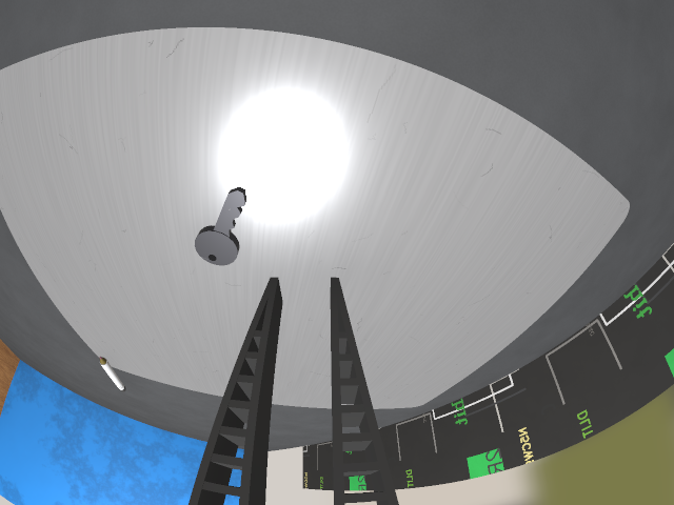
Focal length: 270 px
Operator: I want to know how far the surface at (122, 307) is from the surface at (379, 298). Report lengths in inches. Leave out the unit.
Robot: 6.8
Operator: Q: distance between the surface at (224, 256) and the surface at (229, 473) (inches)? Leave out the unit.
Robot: 3.4
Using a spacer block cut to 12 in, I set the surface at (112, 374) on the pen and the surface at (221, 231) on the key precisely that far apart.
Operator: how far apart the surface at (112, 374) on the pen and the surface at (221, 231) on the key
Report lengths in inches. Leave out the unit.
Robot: 12
